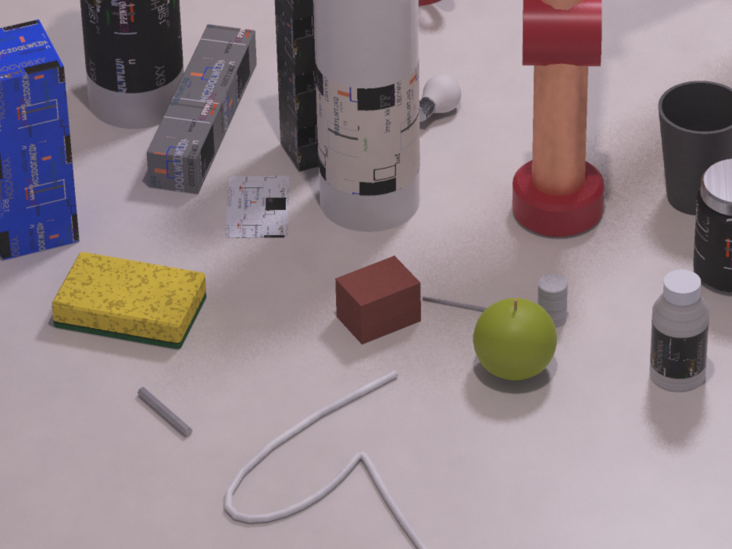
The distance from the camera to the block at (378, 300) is 293 centimetres.
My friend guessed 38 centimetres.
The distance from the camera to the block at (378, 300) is 293 centimetres.
